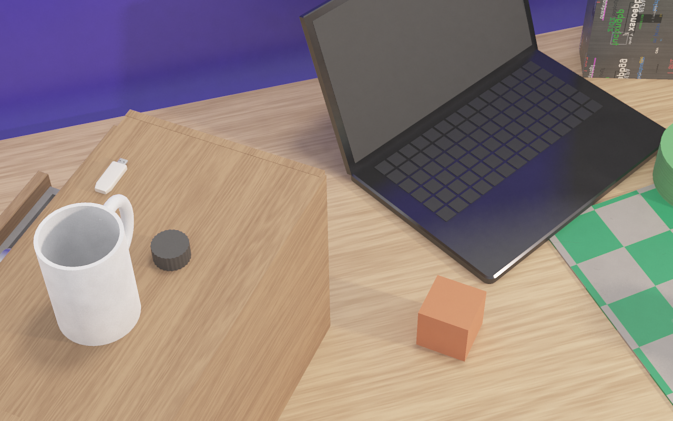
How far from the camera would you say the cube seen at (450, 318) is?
44.2 inches.
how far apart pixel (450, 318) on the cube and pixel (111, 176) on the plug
13.6 inches.
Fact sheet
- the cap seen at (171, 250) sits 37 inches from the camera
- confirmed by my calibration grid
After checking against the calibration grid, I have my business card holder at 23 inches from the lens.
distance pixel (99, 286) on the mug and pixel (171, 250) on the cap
4 inches.
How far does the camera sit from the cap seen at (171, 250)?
37 inches.
